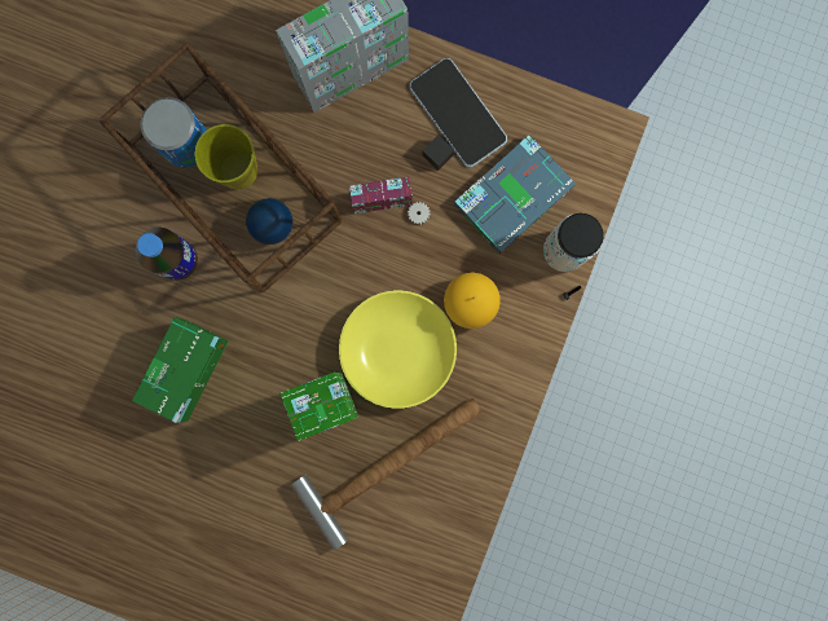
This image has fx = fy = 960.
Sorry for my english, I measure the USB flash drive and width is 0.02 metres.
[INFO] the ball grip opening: 0.06 metres
